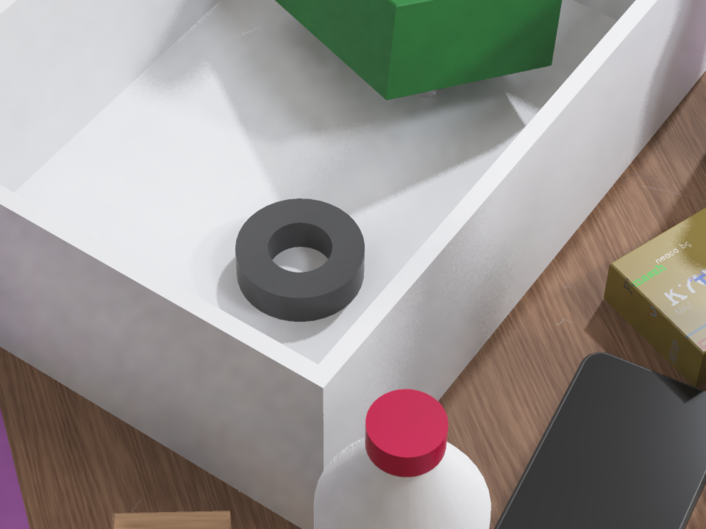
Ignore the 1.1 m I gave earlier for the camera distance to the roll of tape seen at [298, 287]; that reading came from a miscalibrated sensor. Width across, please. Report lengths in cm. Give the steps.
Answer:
Depth ≈ 95.2 cm
Endpoints: (236, 260), (364, 260)
Apparent size = 364 - 236 = 128 px
Focal length ≈ 1930 px
True size = depth * apparent size / focal length = 95.2 * 128 / 1930 = 6.3 cm
